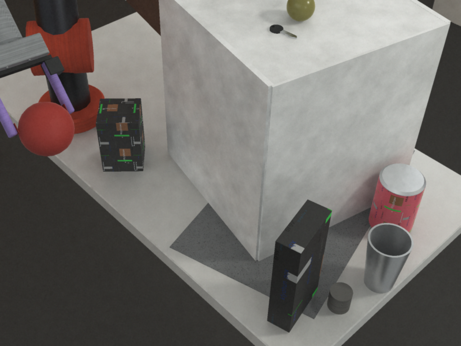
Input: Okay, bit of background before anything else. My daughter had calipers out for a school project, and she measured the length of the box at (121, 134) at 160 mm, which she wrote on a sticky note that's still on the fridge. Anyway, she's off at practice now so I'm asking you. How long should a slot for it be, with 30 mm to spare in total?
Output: 190 mm
